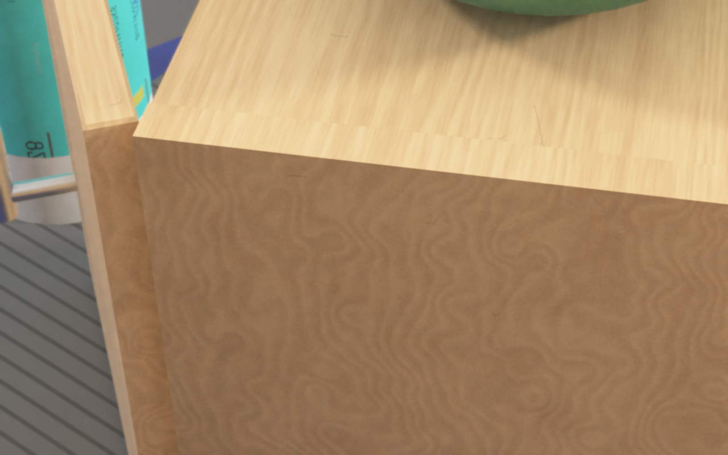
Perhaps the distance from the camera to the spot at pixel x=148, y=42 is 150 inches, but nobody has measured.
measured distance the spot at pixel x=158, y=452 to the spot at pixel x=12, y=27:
10.8 inches
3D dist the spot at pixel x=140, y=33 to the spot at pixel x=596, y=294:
15.6 inches
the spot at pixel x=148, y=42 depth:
89.8 inches
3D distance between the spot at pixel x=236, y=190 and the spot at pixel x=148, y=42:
73.8 inches
